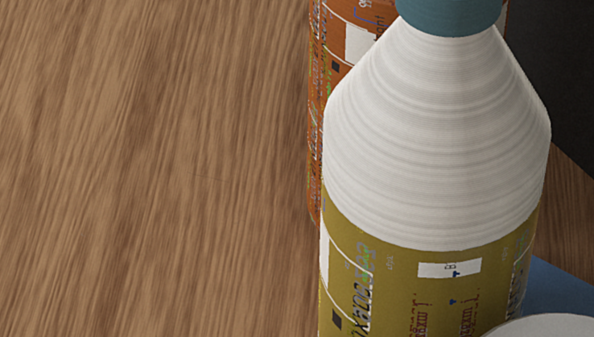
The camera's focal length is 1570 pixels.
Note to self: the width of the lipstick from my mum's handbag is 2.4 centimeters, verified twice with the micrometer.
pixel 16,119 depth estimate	67 centimeters.
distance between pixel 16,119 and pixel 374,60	26 centimeters.
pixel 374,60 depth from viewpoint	45 centimeters.
